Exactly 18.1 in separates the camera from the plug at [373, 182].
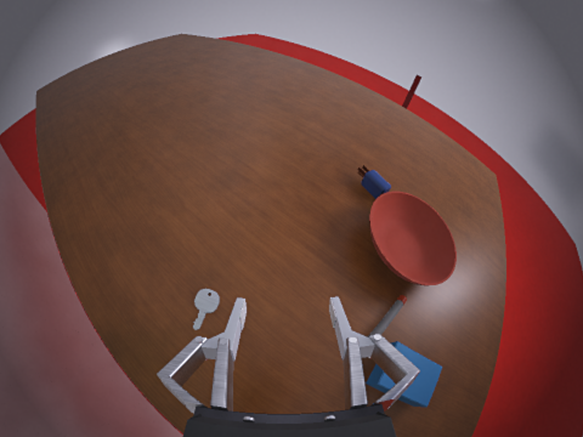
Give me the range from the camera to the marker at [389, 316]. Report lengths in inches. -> 12.3
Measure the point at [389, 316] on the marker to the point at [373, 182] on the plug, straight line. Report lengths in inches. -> 10.6
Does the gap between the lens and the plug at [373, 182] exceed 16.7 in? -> Yes.
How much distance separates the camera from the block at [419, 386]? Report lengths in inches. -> 9
